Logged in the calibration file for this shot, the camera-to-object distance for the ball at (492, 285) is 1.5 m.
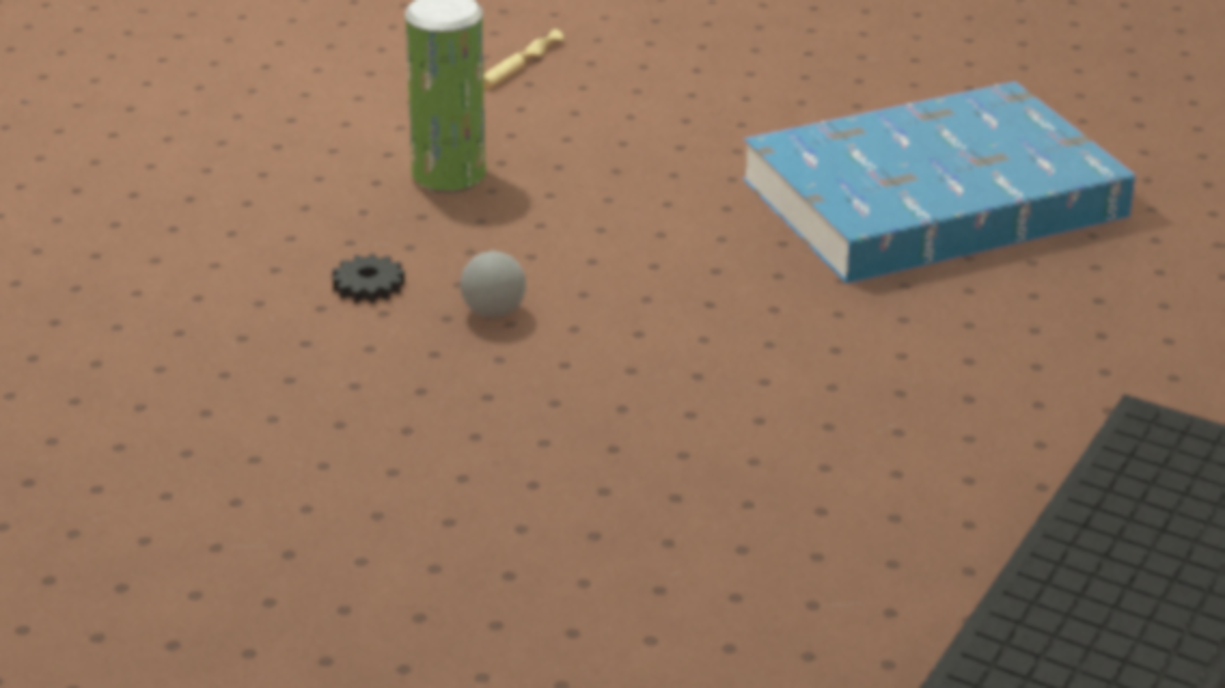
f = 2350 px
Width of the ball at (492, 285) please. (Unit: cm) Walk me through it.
Depth ≈ 150.0 cm, as given
Edge pixels: (460, 285), (525, 285)
Span in the image = 525 - 460 = 65 px
Physical span = depth · span in the image / focal length = 150.0 · 65 / 2350 = 4.1 cm
